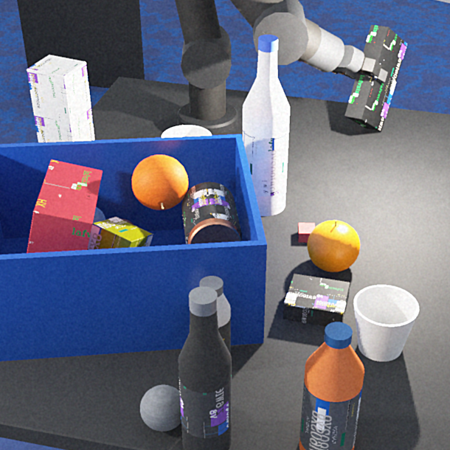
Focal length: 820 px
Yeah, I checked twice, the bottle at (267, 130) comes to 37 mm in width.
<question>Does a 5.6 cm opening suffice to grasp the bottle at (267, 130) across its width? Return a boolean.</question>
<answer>true</answer>
